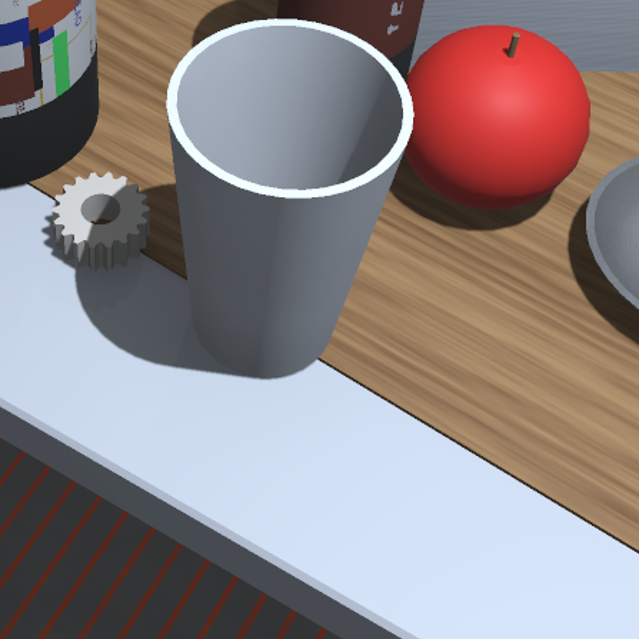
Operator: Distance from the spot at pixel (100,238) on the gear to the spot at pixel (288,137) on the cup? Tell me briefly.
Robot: About 8.2 centimeters.
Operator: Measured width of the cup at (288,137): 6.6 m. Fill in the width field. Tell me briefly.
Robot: That 6.6 m doesn't fit this picture. I'd estimate 6.6 centimeters.
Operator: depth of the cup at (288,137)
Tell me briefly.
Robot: Close to 43.7 centimeters.
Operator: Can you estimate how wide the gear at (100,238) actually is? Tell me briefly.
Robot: My estimate is 3.5 centimeters.
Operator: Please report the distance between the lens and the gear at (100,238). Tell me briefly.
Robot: Roughly 47.2 centimeters from the viewpoint.
